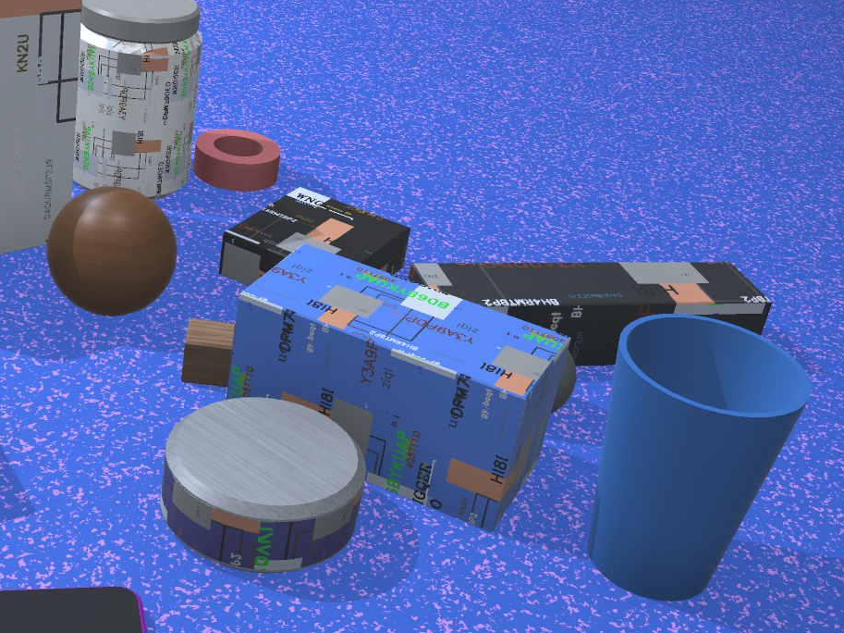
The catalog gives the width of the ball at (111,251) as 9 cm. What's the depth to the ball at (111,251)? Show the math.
Actual size = 9.0 cm (your figure)
Edges: (65, 205), (158, 297)
Size in pixels = √((158 − 65)² + (297 − 205)²) = 131 px
Focal length ≈ 1380 px
Depth = focal length × actual size / size in pixels = 1380 × 9.0 / 131 = 94.8 cm
